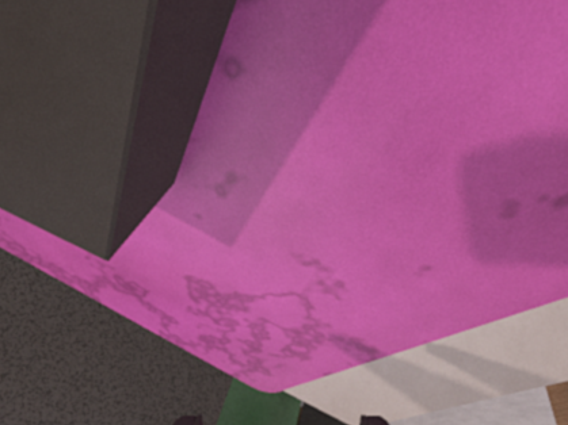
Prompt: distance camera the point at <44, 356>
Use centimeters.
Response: about 42.7 cm

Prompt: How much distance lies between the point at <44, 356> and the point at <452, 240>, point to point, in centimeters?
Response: about 51.2 cm

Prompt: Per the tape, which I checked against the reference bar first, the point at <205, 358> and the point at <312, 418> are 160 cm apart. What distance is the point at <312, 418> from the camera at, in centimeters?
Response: about 152.2 cm

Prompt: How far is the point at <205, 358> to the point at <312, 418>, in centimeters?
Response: 160 cm

